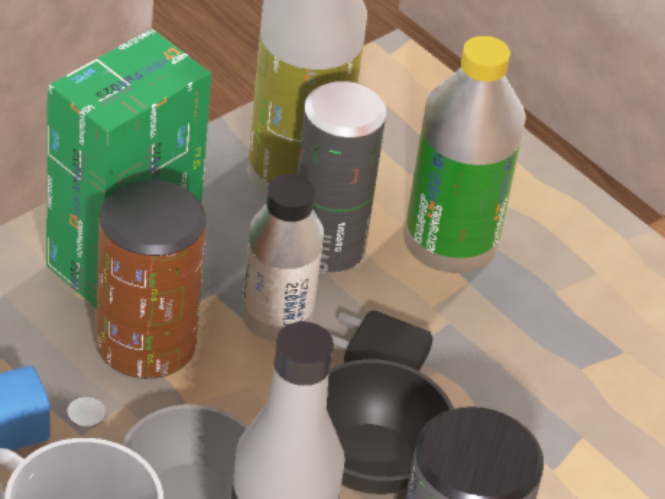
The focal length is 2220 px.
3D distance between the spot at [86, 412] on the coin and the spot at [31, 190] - 0.67 metres.
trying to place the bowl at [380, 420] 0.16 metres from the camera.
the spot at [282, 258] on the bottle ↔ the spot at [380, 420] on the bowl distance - 0.12 metres.
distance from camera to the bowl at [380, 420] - 1.42 metres.
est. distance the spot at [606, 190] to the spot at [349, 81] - 1.43 metres.
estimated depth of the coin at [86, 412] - 1.4 metres.
